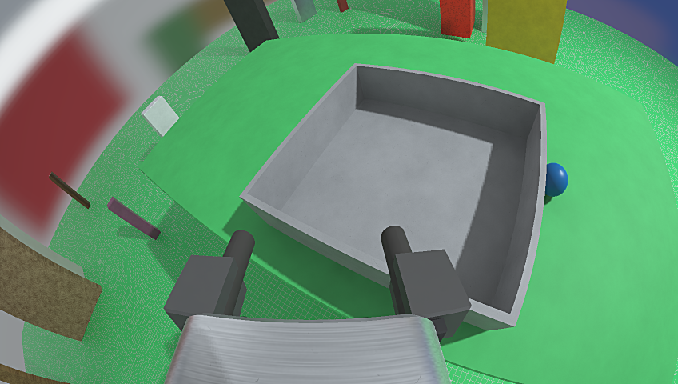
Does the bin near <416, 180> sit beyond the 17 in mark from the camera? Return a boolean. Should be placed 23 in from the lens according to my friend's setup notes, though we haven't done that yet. false
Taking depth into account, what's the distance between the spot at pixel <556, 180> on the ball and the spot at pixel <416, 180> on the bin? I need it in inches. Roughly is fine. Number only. 7
